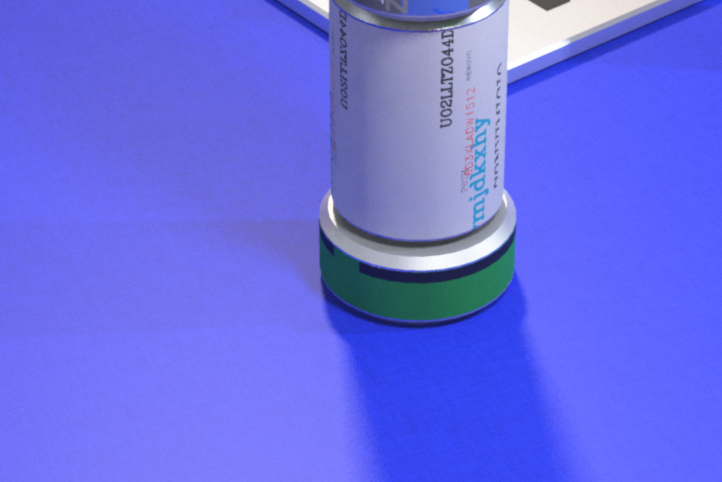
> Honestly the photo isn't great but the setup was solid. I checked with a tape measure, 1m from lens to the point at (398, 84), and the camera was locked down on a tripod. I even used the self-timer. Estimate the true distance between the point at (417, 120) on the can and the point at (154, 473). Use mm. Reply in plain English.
Straight line: 166mm.
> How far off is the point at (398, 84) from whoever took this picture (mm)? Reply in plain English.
It's 1000mm away.
